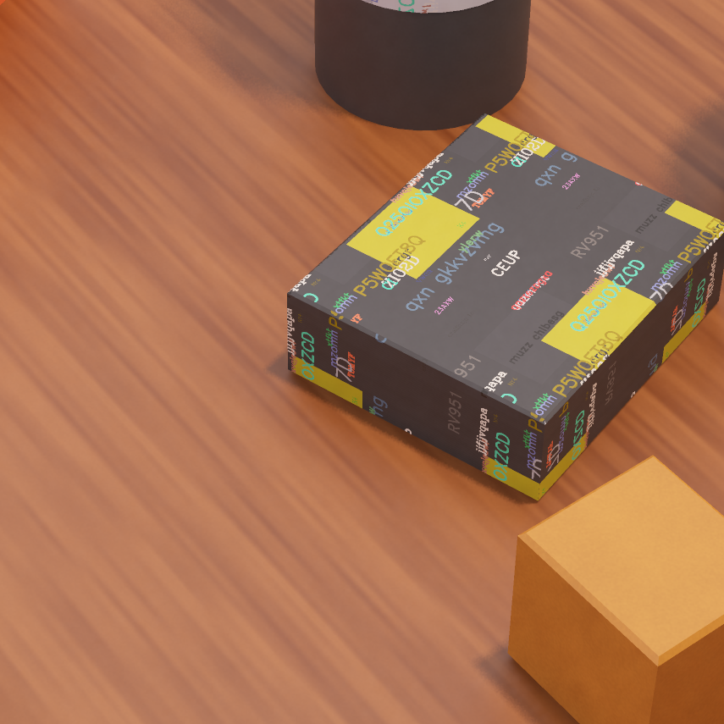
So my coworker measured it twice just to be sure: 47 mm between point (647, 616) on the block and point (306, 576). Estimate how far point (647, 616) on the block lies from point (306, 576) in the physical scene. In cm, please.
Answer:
4.7 centimeters
